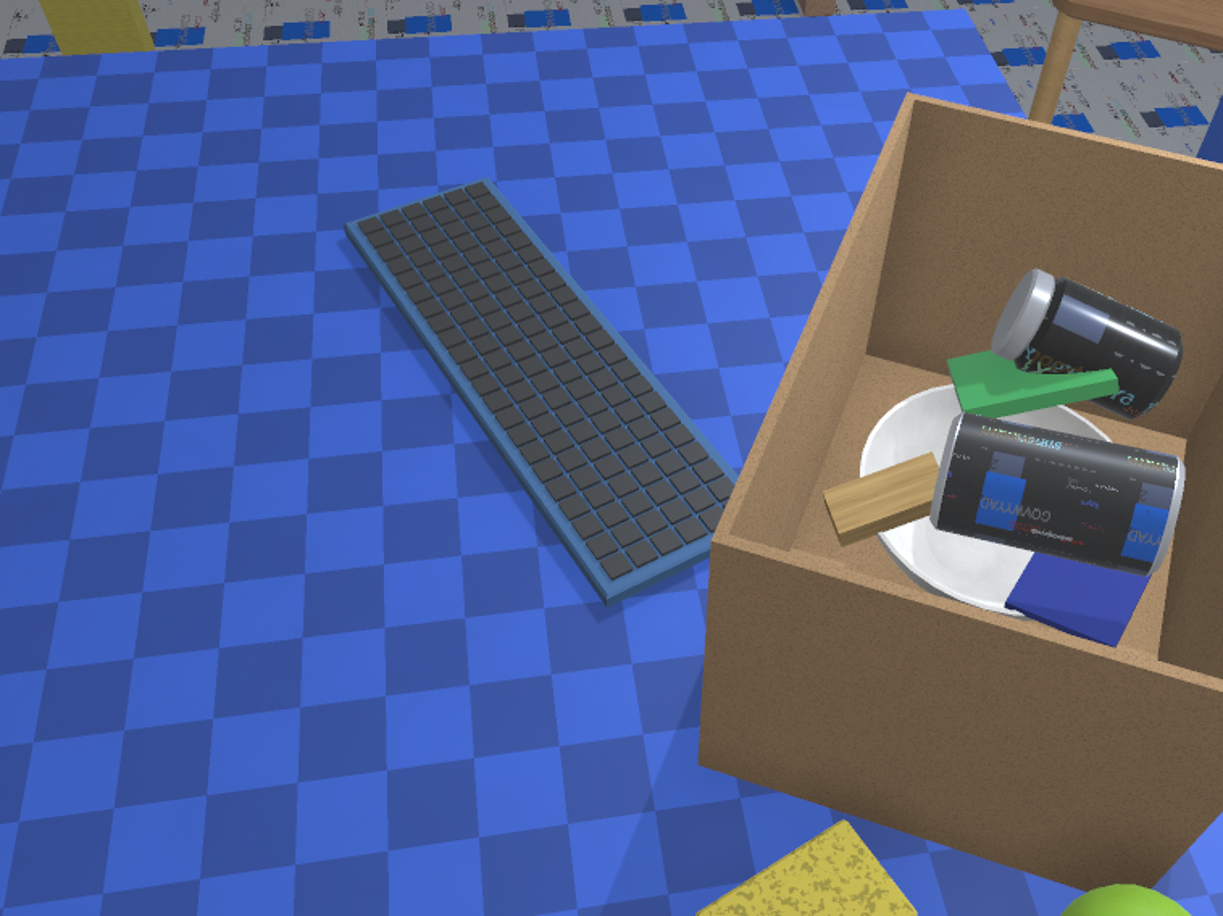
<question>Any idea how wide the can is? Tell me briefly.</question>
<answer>Just about 0.064 m.</answer>
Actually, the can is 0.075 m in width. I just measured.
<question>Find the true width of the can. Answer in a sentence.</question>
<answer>That's given as 0.075 m.</answer>
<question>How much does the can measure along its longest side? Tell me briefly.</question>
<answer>0.142 m end to end.</answer>
